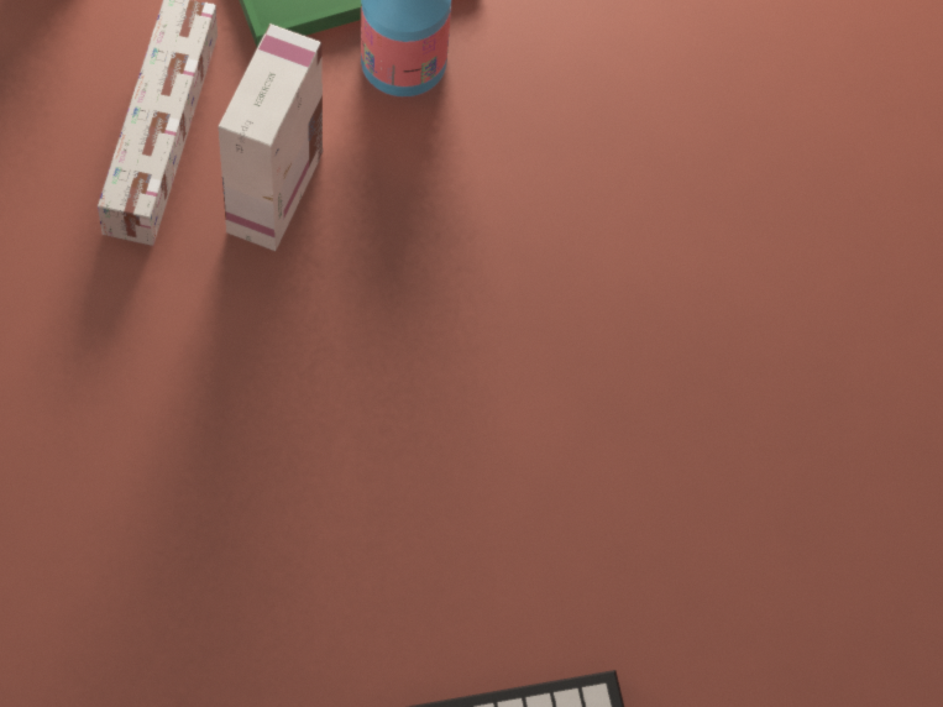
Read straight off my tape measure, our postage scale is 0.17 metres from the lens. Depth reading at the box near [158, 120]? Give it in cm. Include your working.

True size ≈ 18.6 cm
Endpoints: (122, 237), (194, 2)
Size in the image = √((194 − 122)² + (237 − 2)²) = 246 px
Focal length ≈ 2770 px
Distance = focal length × true size ÷ size in the image = 2770 × 18.6 ÷ 246 = 209.4 cm
